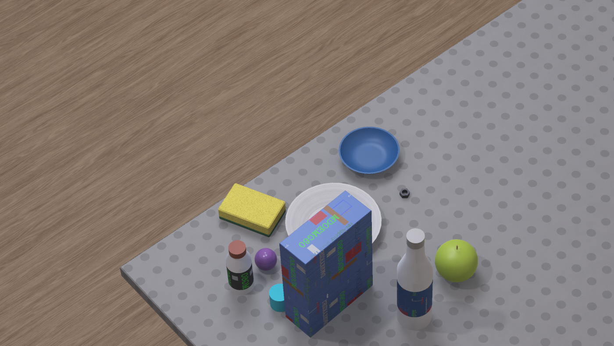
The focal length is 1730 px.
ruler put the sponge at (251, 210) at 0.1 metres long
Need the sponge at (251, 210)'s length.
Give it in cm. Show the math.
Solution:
Real span = 10.0 cm (given)
There's nothing to calculate: the length is 10.0 cm.
